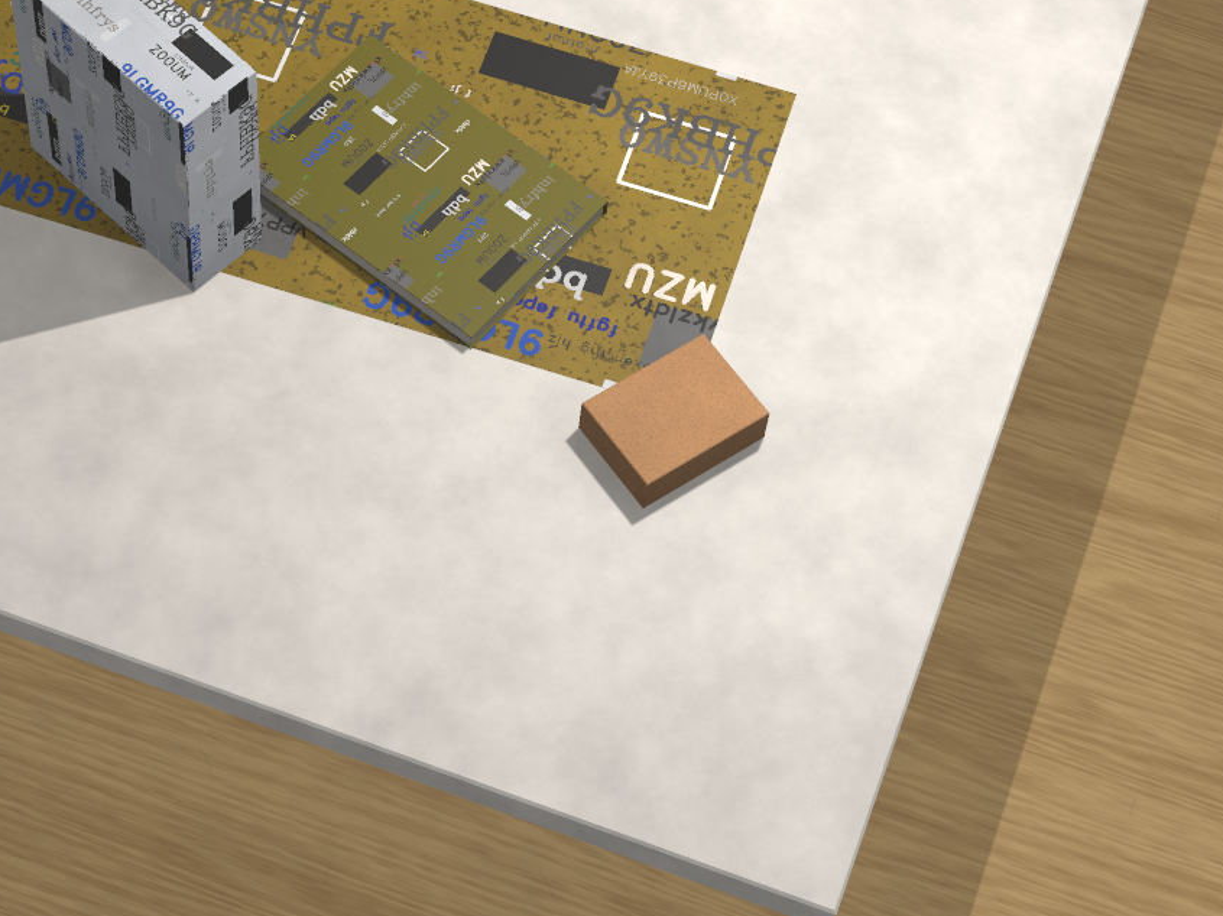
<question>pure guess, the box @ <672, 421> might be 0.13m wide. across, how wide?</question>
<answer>0.11m</answer>
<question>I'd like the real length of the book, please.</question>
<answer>0.22m</answer>
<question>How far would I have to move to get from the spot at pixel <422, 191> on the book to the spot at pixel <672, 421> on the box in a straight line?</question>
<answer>0.25m</answer>
